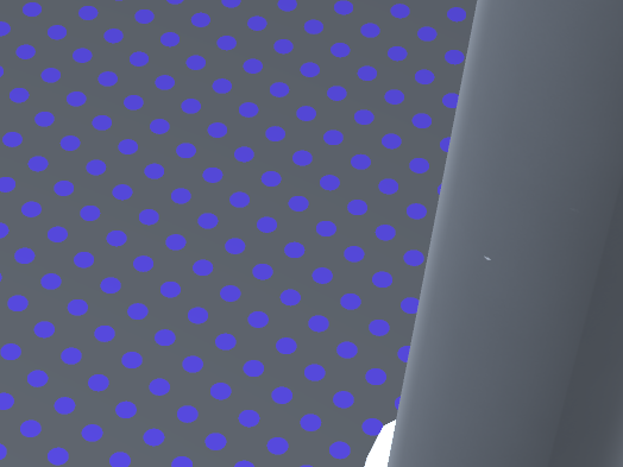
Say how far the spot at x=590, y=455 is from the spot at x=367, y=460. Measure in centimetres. About 15.7 centimeters.
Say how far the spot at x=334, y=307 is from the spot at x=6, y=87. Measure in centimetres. 25.1 centimeters or so.
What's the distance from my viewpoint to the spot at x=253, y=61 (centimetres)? Roughly 215.4 centimeters.
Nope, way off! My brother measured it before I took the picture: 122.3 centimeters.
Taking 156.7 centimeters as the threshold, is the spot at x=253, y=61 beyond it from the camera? No
